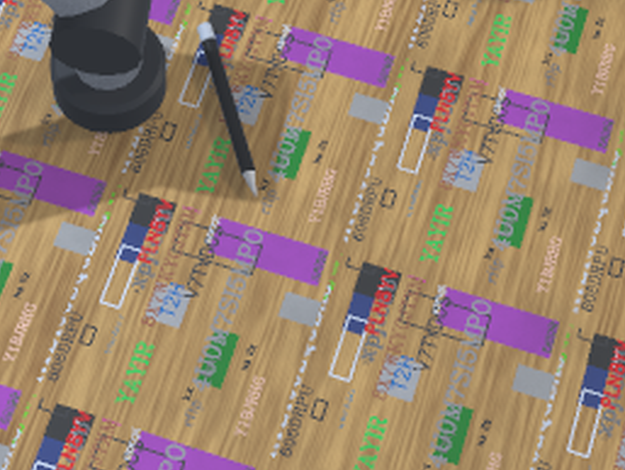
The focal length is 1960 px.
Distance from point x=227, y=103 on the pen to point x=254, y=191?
0.07 meters
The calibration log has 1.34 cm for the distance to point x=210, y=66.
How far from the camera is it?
That 1.34 cm doesn't fit this picture. I'd estimate 1.34 meters.
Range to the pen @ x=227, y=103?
1.33 meters
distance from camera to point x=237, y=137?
1.32 meters
